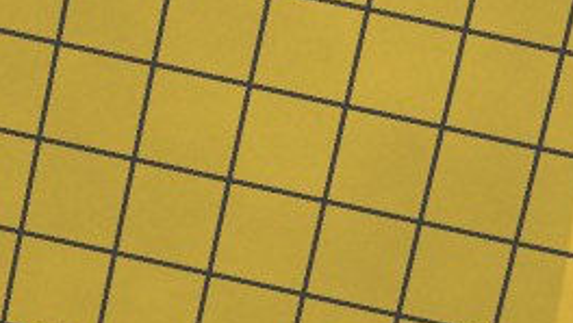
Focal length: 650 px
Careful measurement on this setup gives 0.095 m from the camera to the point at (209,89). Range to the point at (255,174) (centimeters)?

9.7 centimeters

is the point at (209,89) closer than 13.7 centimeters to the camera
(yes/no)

Yes

